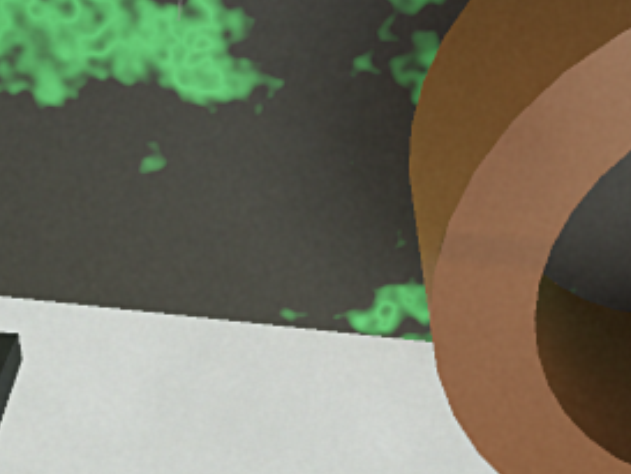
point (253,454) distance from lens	260 mm
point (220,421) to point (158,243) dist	49 mm
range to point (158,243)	227 mm
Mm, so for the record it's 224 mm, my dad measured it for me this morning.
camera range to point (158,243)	224 mm
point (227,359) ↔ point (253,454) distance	27 mm
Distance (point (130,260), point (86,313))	18 mm
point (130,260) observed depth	226 mm
